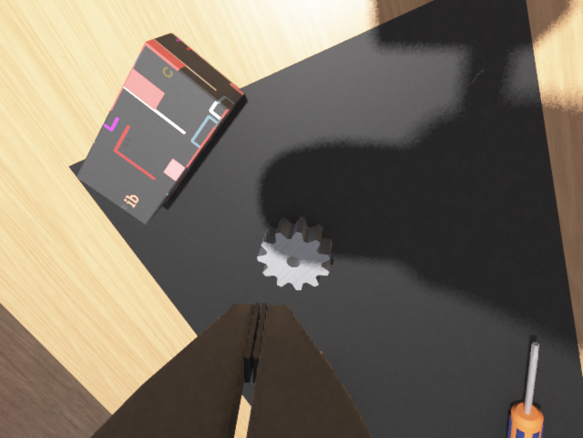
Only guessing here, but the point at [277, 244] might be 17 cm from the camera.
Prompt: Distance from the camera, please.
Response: 23.2 cm

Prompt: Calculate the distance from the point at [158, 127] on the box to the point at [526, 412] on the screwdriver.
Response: 30.5 cm

